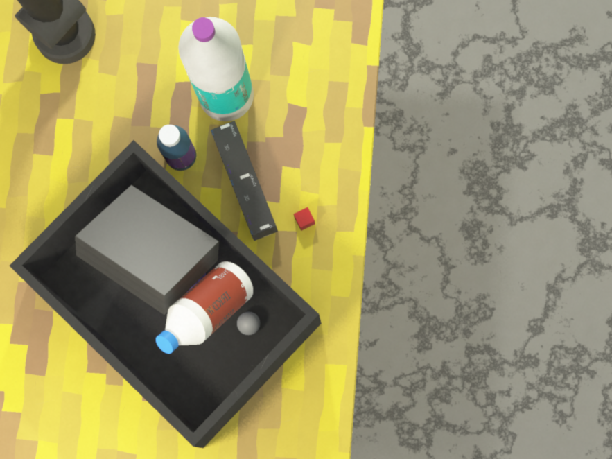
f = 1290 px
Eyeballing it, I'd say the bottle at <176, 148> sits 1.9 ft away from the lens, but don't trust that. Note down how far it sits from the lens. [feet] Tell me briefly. I'd estimate 6.3 ft.
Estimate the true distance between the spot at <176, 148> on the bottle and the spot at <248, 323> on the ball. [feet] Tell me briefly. Straight line: 0.9 ft.
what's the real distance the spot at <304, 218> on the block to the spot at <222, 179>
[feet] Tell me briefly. The distance is about 0.5 ft.
